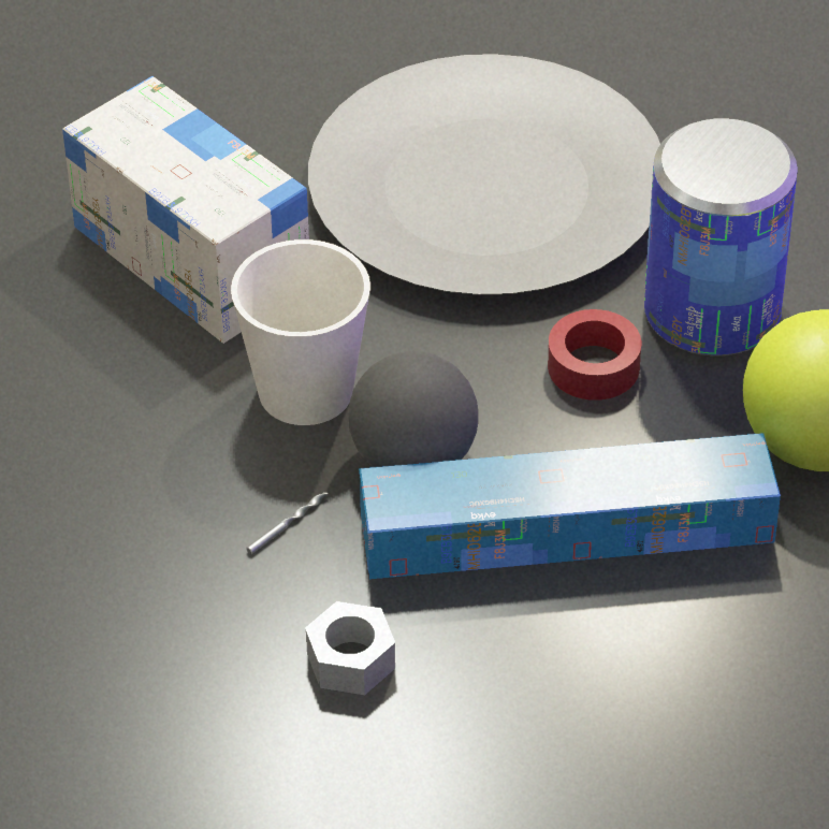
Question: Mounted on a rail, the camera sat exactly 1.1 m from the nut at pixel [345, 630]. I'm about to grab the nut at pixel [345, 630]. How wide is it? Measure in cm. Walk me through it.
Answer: Distance = 110.0 cm (from the question)
Opposite edges: (307, 648), (394, 648)
Size in the image = 394 - 307 = 87 px
Focal length ≈ 2990 px
Physical size = distance · size in the image / focal length = 110.0 · 87 / 2990 = 3.2 cm
